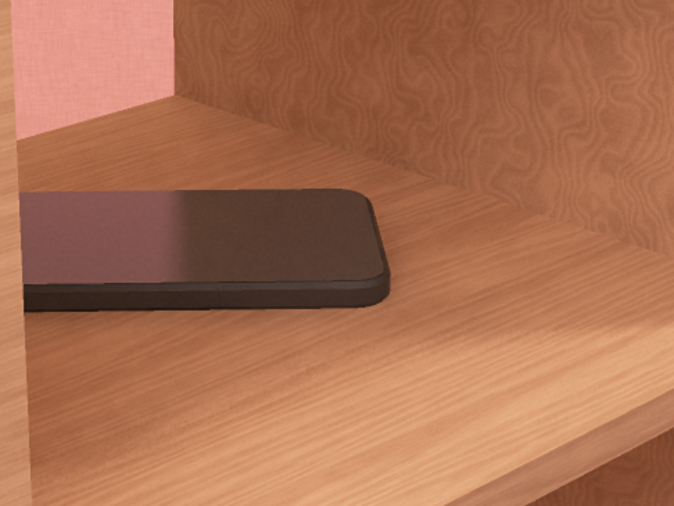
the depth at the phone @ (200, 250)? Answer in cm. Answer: 59.6 centimetres
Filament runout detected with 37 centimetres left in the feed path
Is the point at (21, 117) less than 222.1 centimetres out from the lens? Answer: no
